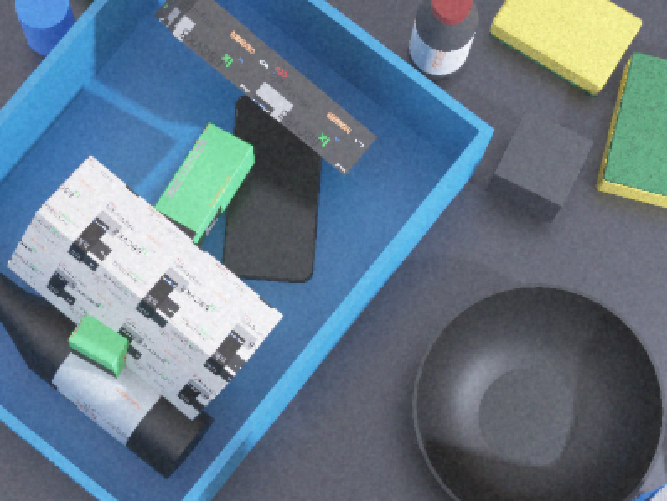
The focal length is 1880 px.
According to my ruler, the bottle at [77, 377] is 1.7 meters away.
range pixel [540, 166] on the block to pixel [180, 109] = 0.35 meters.
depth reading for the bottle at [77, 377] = 1.7 meters.
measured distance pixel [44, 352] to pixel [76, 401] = 0.05 meters.
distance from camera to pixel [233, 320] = 1.63 meters.
